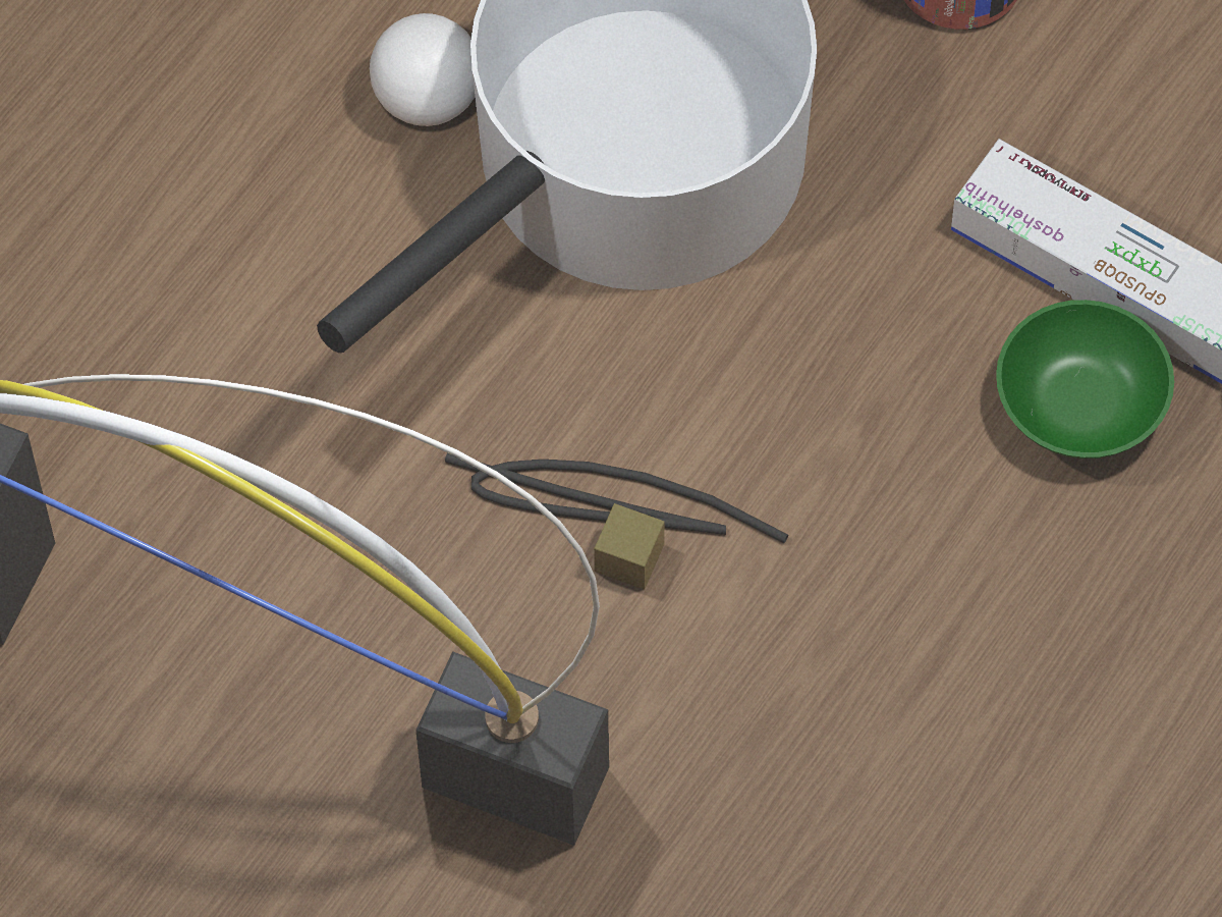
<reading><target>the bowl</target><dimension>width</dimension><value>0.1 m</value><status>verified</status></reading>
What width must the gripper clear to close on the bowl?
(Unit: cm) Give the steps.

True size ≈ 10.0 cm, as given
So the width is 10.0 cm.
